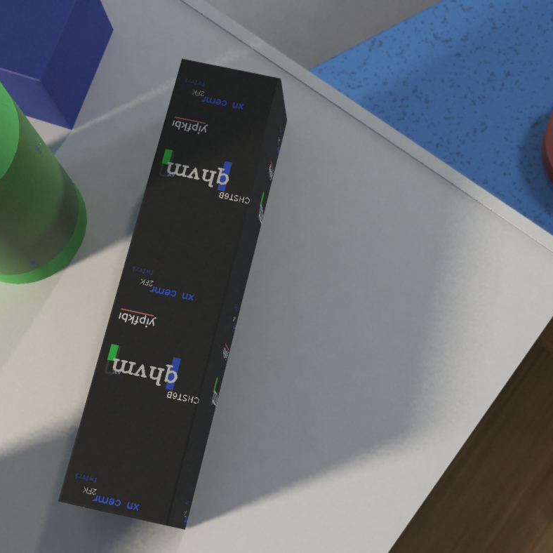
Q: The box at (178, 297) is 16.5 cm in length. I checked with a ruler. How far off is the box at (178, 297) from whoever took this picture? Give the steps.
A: Real span = 16.5 cm (given)
Edge pixels: (121, 515), (233, 69)
Apparent span = √((233 − 121)² + (515 − 69)²) = 460 px
Focal length ≈ 1110 px
Distance = focal length × real span ÷ apparent span = 1110 × 16.5 ÷ 460 = 39.8 cm
